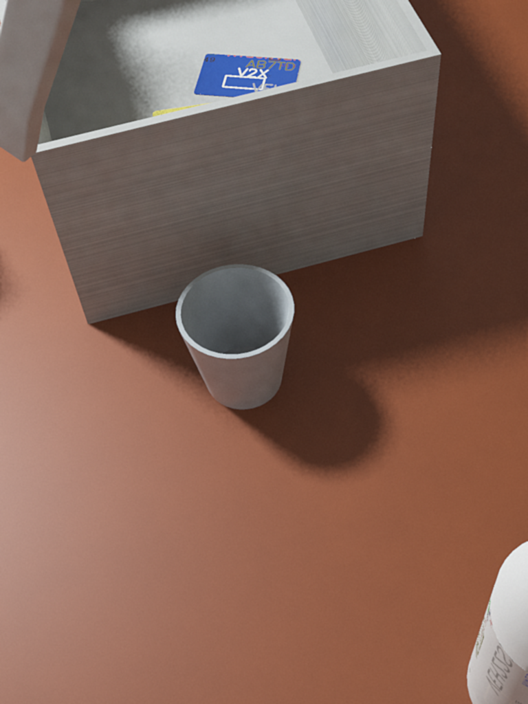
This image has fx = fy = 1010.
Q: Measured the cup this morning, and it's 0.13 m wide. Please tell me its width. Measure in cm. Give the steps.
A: Real size ≈ 13.0 cm (as stated)
Answer: 13.0 cm
